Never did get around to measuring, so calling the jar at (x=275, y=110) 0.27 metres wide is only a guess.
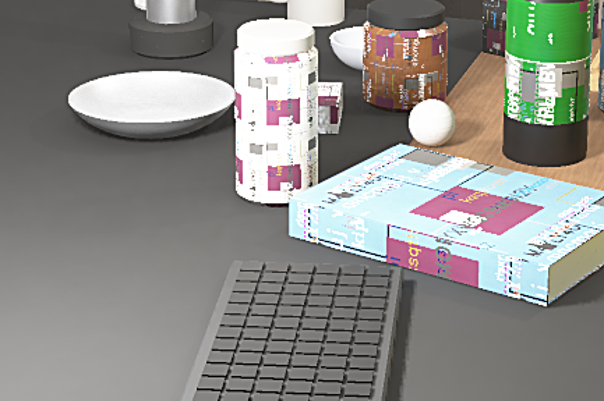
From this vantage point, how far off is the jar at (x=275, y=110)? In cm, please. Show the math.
Real span ≈ 6.7 cm
Edge pixels: (236, 113), (317, 113)
Apparent span = 317 − 236 = 81 px
Focal length ≈ 1800 px
Depth = focal length × real span ÷ apparent span = 1800 × 6.7 ÷ 81 = 148.9 cm
